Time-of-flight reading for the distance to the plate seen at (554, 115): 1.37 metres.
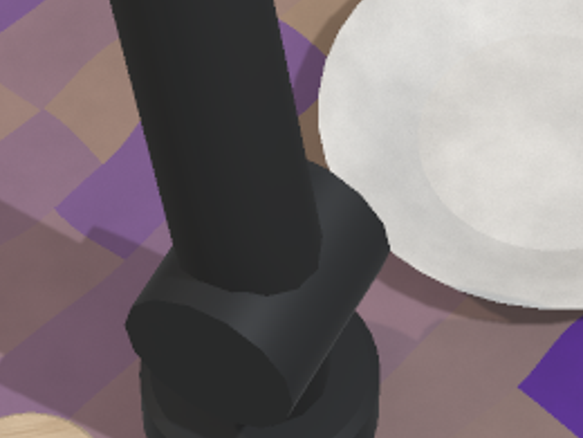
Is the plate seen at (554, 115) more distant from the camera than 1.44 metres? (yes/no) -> No.
